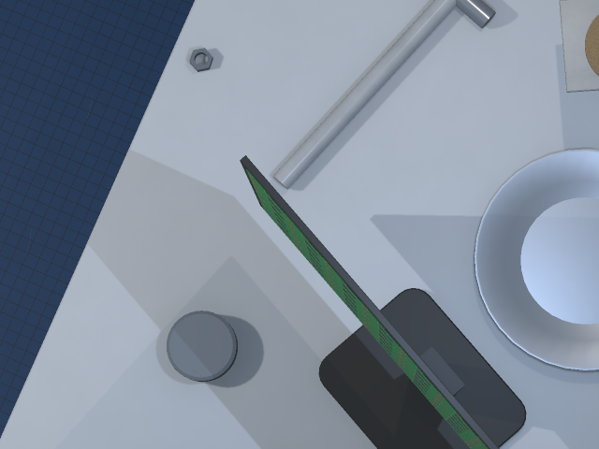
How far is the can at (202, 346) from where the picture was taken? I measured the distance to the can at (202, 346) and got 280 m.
That 280 m doesn't fit this picture. I'd estimate 2.5 m.
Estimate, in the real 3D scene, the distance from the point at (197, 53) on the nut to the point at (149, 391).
0.42 m.
